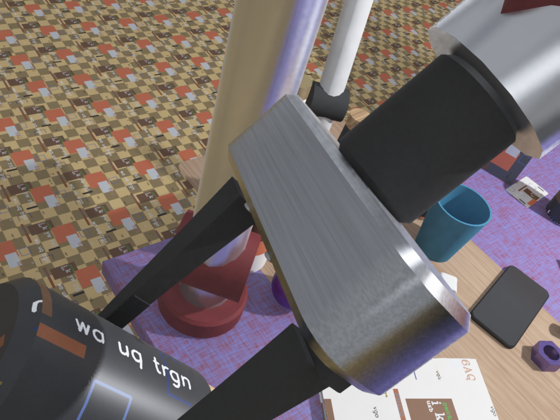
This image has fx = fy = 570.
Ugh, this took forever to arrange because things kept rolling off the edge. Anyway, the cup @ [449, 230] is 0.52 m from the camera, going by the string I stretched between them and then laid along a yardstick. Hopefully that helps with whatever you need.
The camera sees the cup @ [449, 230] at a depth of 0.52 m.
